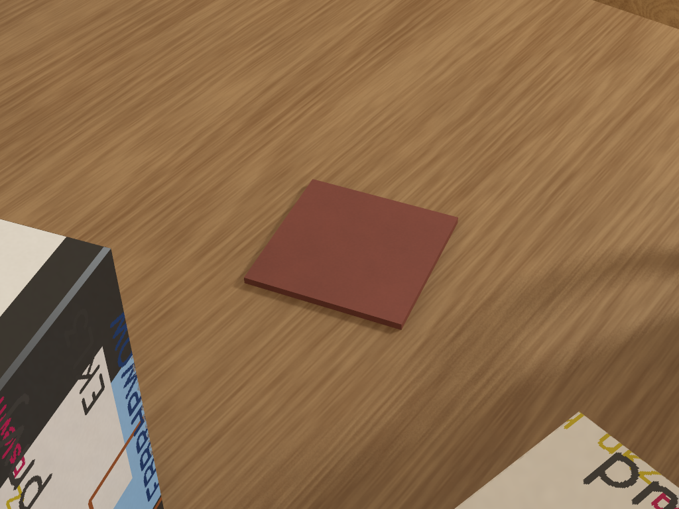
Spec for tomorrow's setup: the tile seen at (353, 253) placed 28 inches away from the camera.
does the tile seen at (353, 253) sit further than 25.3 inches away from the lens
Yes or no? no
